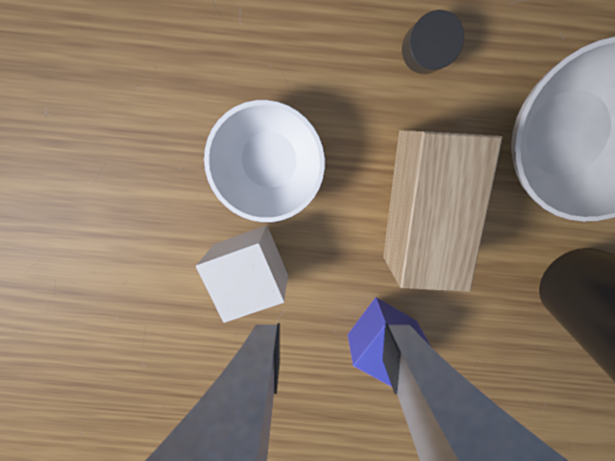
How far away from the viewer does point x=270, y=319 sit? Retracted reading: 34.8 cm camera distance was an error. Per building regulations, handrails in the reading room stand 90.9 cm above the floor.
The camera is 30.5 cm from point x=270, y=319.
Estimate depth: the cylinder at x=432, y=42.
Around 22.4 cm.
